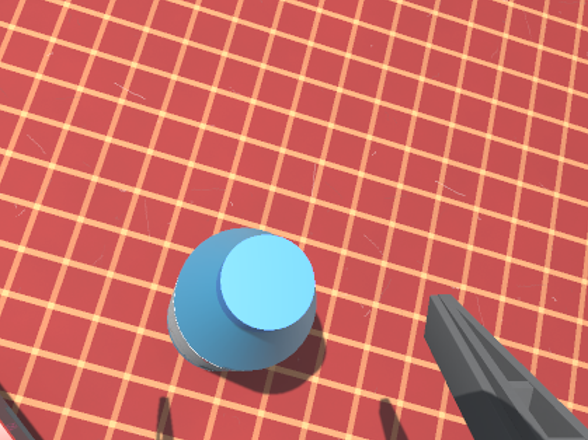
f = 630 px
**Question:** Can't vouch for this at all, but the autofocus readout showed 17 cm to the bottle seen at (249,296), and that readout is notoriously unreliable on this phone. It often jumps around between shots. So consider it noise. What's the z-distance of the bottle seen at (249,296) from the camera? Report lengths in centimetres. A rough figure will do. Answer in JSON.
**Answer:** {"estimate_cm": 20}

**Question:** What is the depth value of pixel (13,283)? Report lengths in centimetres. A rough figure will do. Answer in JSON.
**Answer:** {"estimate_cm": 31}

